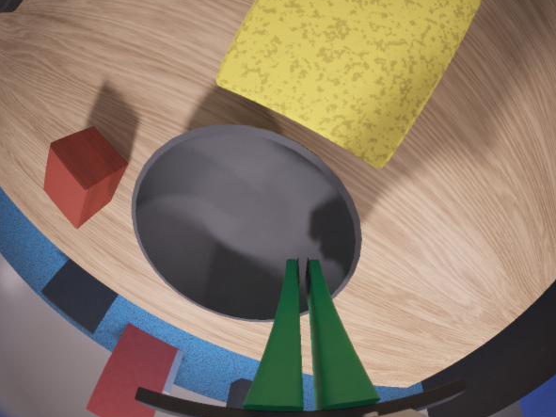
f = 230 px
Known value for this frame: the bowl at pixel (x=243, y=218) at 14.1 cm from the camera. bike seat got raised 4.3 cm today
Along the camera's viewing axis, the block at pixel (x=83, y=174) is 9.9 cm out.
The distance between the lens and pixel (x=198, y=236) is 14.7 cm.
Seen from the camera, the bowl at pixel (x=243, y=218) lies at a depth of 14.1 cm.
